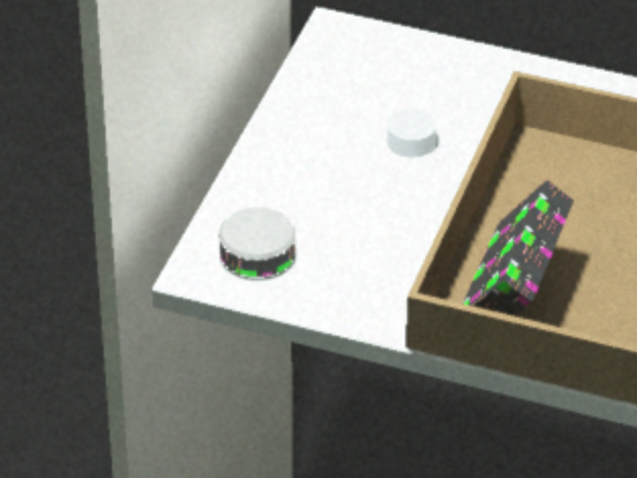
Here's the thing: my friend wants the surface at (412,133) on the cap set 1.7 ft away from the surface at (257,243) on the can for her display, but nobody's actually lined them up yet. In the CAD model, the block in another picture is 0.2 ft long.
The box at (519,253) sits 8.8 ft from the camera.
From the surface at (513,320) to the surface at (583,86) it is 1.3 ft.
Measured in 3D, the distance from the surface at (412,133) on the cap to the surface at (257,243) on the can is 0.9 ft.
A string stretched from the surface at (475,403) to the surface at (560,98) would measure 3.5 ft.
